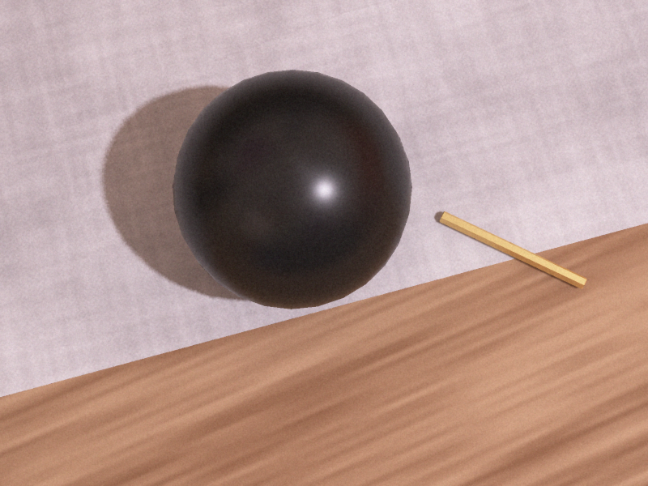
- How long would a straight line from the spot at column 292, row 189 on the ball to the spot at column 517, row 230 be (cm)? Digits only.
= 9.5
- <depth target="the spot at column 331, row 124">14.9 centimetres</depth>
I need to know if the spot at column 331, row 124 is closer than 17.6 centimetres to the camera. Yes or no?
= yes
